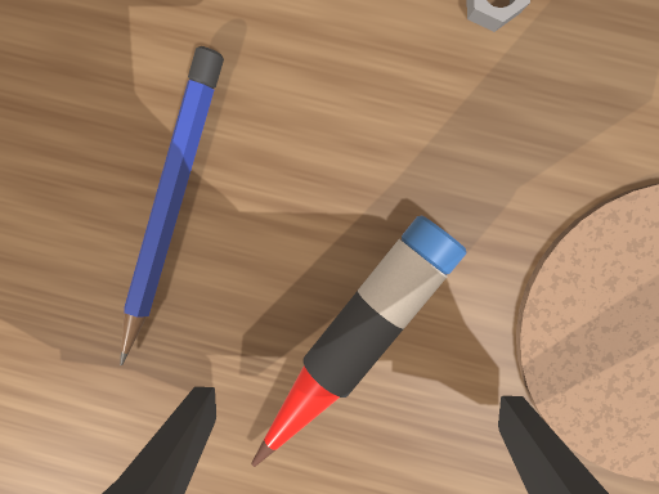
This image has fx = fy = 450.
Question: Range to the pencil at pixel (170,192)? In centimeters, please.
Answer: The pencil at pixel (170,192) is at a depth of 14.3 centimetres.

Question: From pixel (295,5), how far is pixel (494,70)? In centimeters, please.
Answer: The Euclidean distance from pixel (295,5) to pixel (494,70) measures 6.6 centimetres.

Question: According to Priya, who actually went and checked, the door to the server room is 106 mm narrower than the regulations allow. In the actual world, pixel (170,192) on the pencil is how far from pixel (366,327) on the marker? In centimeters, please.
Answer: From pixel (170,192) on the pencil to pixel (366,327) on the marker it is 7.5 centimetres.

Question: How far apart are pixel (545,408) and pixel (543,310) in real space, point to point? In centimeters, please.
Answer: Measured in 3D, the distance from pixel (545,408) to pixel (543,310) is 3.3 centimetres.

